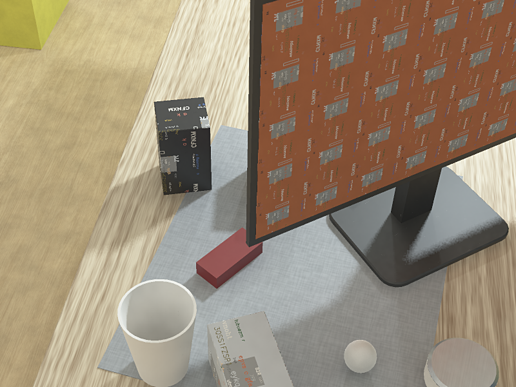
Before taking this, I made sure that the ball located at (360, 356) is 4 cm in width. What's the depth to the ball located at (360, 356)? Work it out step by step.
True size ≈ 4.0 cm (given)
Opposite edges: (344, 356), (376, 356)
Apparent size = 376 − 344 = 32 px
Focal length ≈ 820 px
Distance from the camera = focal length × true size ÷ apparent size = 820 × 4.0 ÷ 32 = 102.5 cm
